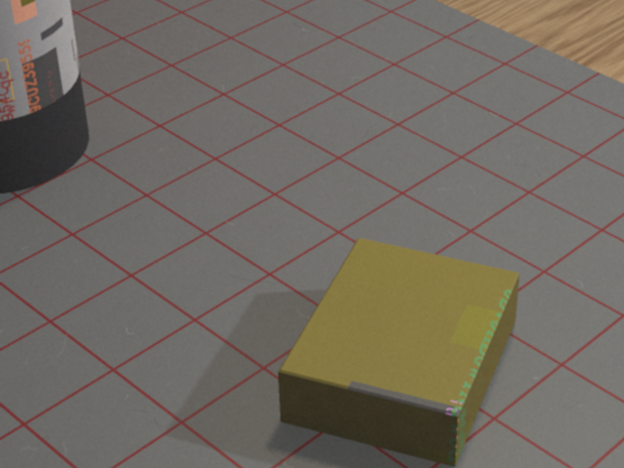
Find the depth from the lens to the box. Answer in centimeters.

52.9

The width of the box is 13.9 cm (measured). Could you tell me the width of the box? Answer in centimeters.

13.9

